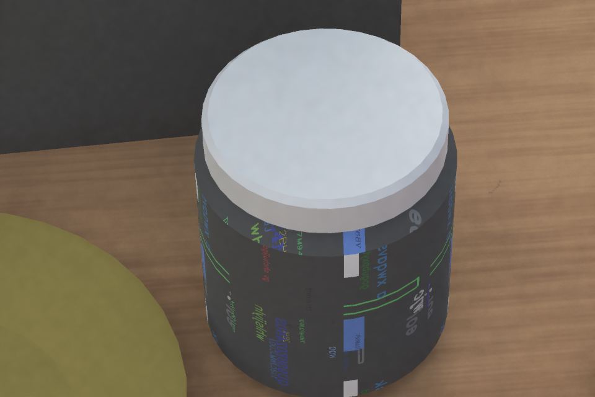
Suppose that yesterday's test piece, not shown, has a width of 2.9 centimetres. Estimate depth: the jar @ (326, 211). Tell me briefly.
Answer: The depth of the jar @ (326, 211) is 60.7 centimetres.
